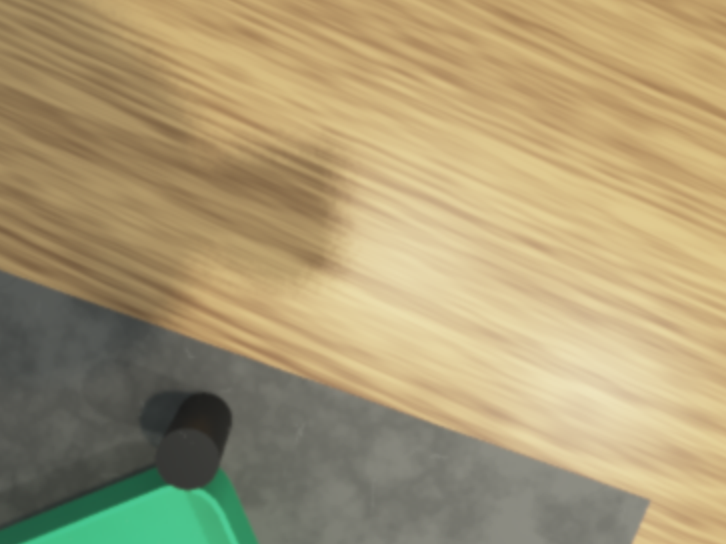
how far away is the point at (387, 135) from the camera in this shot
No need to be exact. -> about 19 in
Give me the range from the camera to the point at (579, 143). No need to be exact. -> about 19 in
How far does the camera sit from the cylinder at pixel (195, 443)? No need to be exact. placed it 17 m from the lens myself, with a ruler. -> It looks closer to 17 in, so I'd double-check that 17 m.
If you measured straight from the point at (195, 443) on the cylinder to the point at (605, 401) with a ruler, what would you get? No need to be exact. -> about 8 in
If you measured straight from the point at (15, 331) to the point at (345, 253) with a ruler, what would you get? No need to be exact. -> about 7 in
